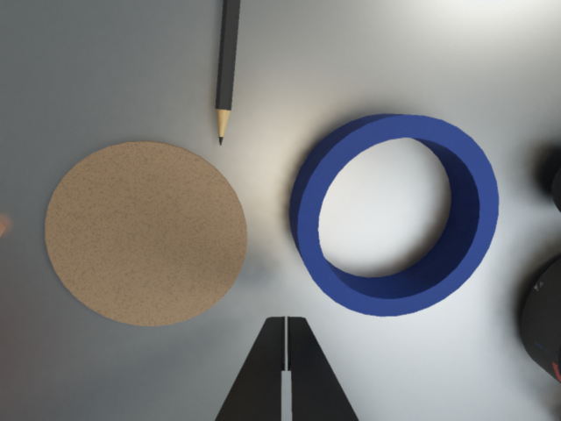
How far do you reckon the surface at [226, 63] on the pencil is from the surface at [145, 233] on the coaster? ~8.5 cm
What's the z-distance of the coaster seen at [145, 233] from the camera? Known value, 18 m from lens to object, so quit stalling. That 18 m doesn't fit this picture. I'd estimate 18 cm.
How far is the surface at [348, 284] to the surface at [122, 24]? ~15.1 cm
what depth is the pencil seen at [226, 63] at ~16.3 cm
